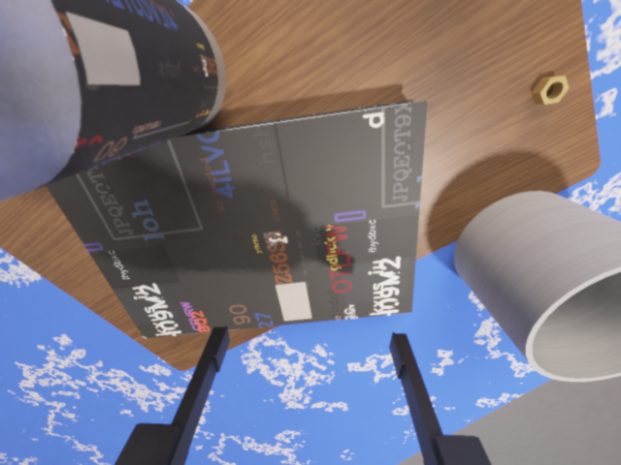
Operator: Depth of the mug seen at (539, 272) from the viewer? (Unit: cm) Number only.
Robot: 13
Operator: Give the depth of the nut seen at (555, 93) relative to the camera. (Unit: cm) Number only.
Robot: 15
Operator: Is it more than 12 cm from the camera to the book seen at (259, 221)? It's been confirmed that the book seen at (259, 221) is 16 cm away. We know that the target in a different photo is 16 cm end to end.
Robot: yes
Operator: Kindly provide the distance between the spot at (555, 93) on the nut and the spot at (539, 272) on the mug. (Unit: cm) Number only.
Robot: 10
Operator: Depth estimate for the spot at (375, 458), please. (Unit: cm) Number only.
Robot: 36
